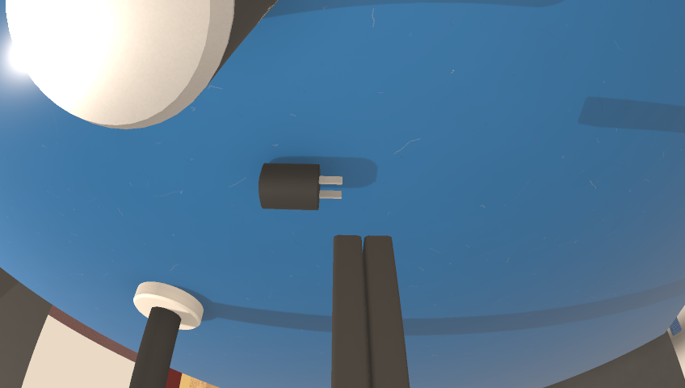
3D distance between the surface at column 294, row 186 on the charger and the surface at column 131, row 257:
24 cm.
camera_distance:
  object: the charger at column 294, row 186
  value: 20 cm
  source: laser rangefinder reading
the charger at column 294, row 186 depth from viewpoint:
20 cm.
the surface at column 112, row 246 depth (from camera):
29 cm.
